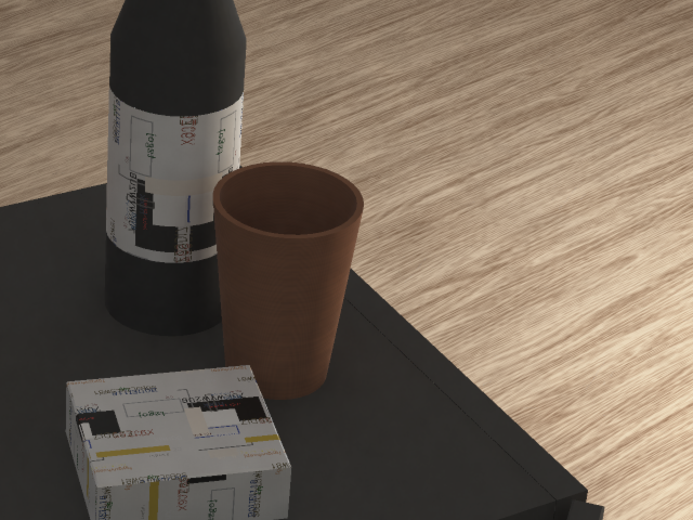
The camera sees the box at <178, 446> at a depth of 93.8 centimetres.
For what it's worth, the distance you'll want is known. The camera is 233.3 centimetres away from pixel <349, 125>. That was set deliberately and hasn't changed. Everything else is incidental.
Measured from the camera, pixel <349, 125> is 233.3 centimetres away.
